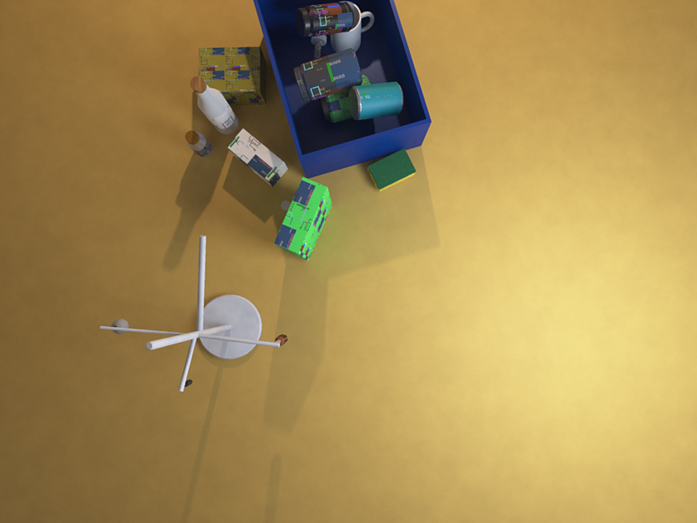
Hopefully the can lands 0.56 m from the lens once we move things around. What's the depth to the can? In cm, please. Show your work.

Physical span ≈ 7.1 cm
Opposite edges: (374, 84), (378, 117)
Span in the image = √((378 - 374)² + (117 - 84)²) = 33 px
Focal length ≈ 490 px
Depth = focal length × physical span / span in the image = 490 × 7.1 / 33 = 105.4 cm
